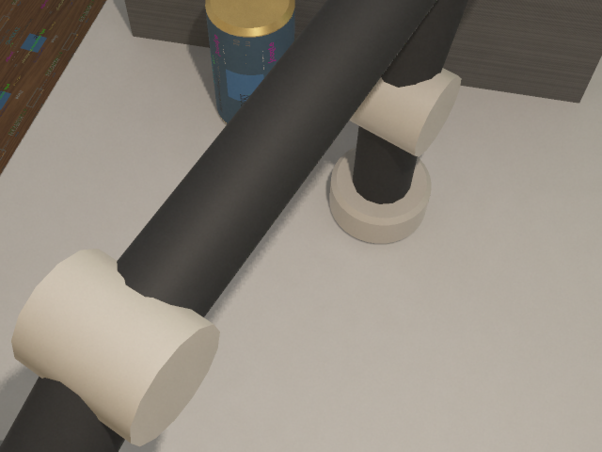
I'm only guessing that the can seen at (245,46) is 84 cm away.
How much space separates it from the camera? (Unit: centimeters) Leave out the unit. 60.5
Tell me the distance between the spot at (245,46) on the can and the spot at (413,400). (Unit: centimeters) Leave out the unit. 27.9
